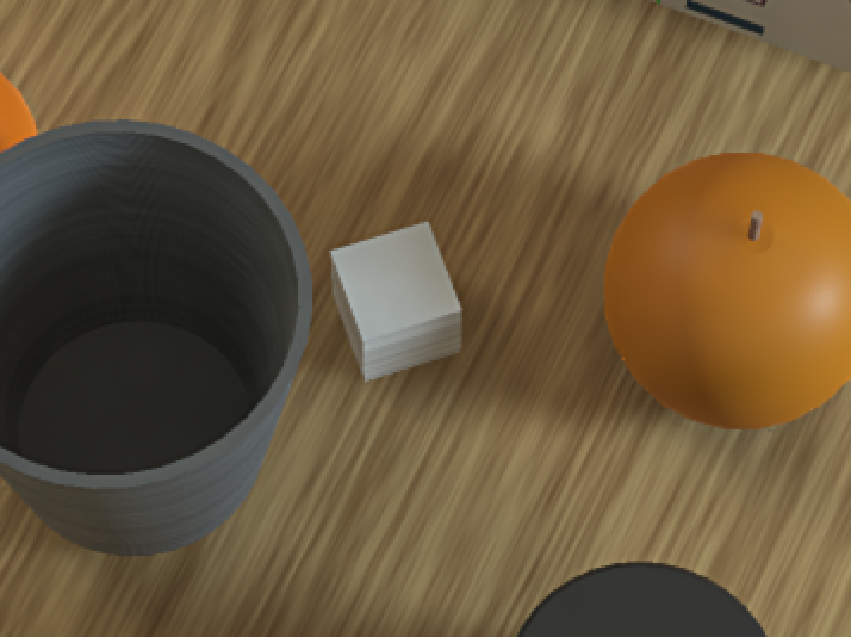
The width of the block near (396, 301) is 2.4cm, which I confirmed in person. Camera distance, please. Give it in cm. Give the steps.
True span = 2.4 cm (as stated)
Edge pixels: (343, 317), (450, 284)
Apparent span = sqrt((450 - 343)^2 + (317 - 284)^2) = 112 px
Focal length: about 3490 px
Distance from the camera = focal length * true span / apparent span = 3490 * 2.4 / 112 = 74.8 cm
